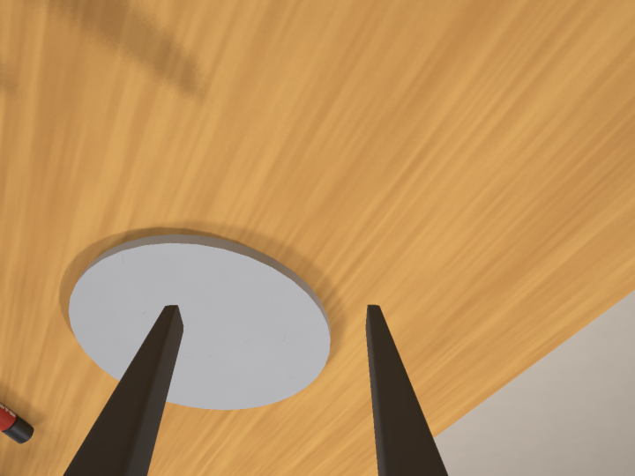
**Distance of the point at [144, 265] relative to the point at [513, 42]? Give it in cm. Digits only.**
12

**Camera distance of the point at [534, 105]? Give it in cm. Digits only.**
12

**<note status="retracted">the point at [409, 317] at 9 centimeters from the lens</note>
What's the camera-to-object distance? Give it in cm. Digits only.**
17

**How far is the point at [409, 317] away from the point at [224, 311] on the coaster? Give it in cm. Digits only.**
6

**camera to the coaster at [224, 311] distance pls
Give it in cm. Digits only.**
17

